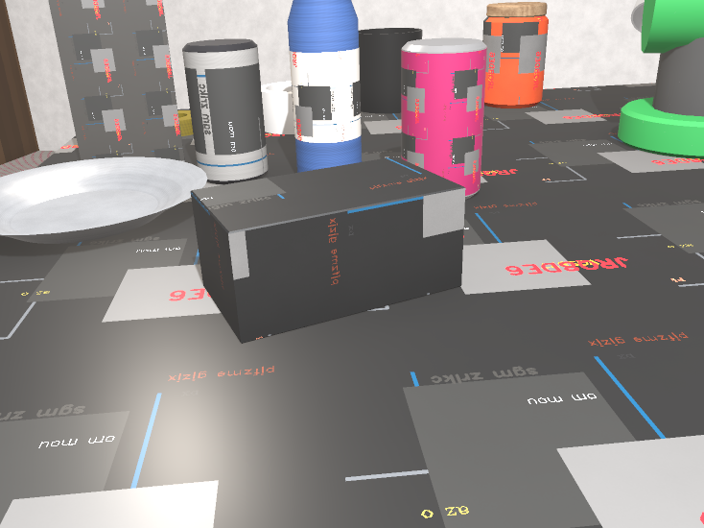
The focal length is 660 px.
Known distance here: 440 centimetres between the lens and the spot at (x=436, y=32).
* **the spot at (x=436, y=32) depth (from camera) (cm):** 440
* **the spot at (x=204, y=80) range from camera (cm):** 73
